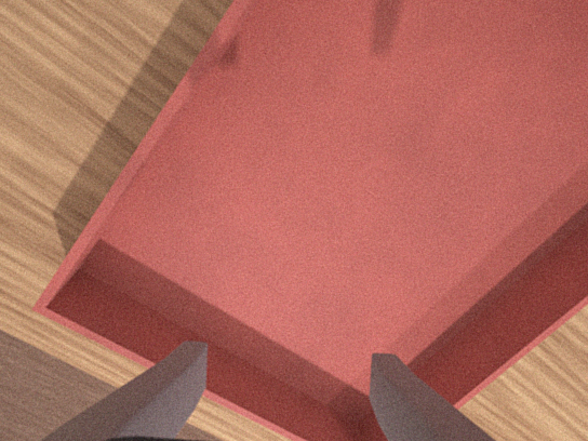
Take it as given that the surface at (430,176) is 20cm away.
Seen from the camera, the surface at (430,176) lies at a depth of 20cm.
